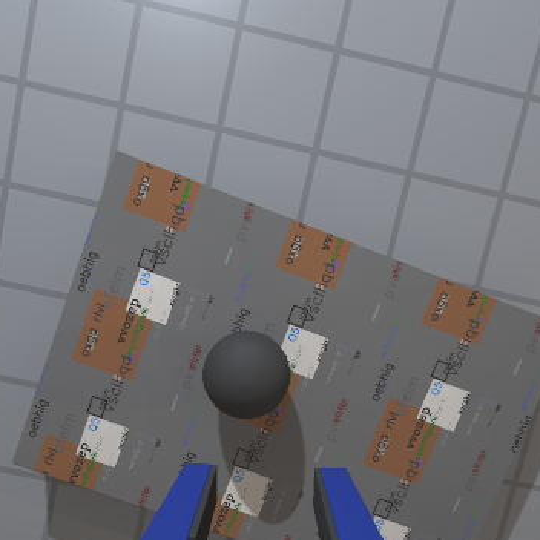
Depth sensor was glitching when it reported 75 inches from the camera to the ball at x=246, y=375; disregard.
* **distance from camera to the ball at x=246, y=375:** 7 inches
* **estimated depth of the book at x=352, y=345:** 8 inches
